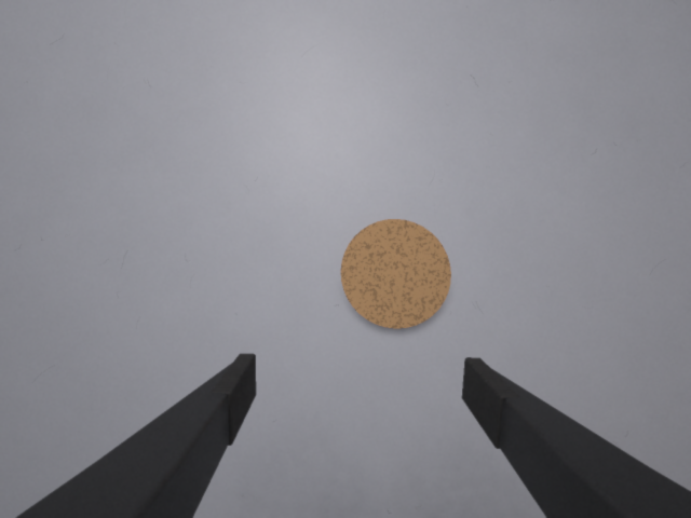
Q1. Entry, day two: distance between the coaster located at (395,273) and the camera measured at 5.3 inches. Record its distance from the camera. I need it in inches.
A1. The answer is 5.3 inches.

